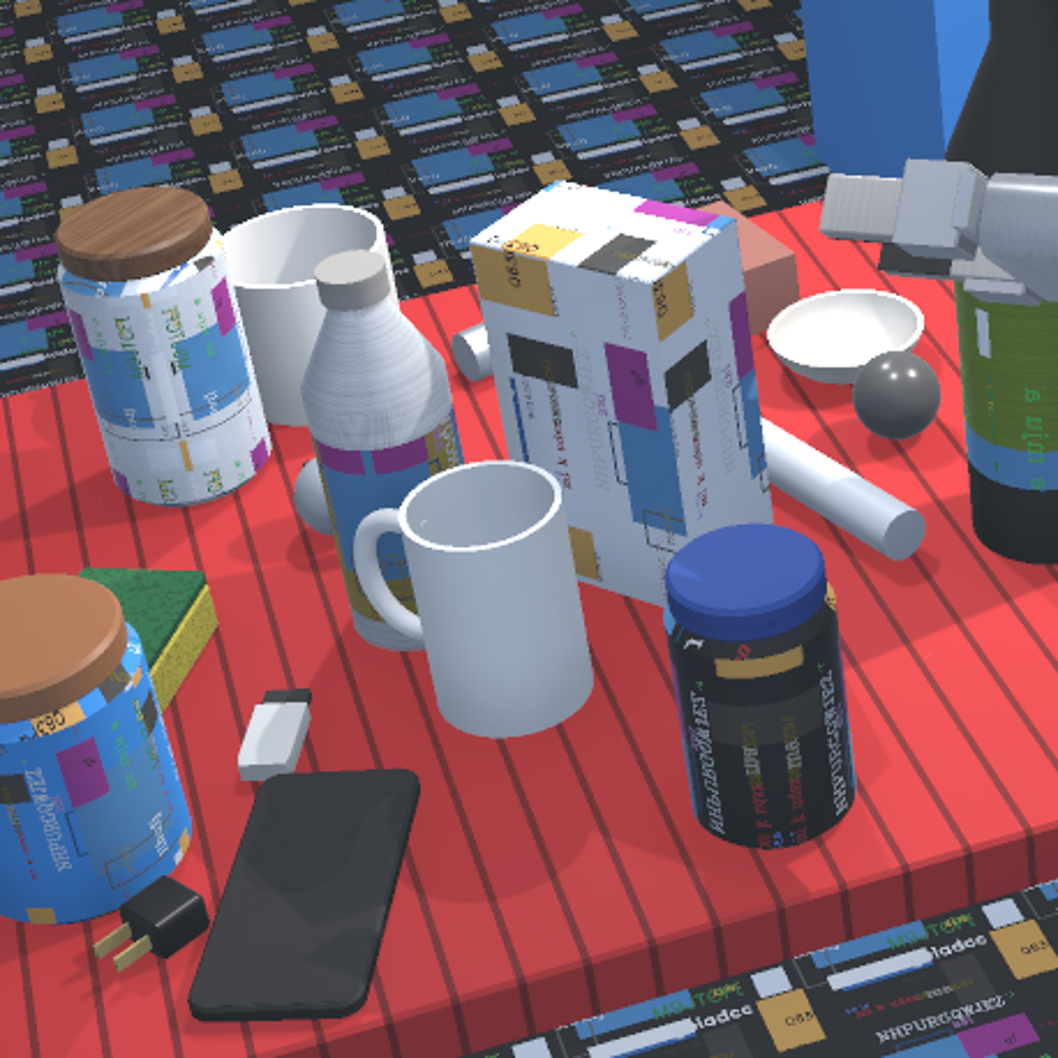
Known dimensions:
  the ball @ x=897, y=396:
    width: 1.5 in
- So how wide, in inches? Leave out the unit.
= 1.5
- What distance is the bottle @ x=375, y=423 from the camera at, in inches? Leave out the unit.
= 42
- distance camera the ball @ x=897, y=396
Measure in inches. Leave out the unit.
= 47.2
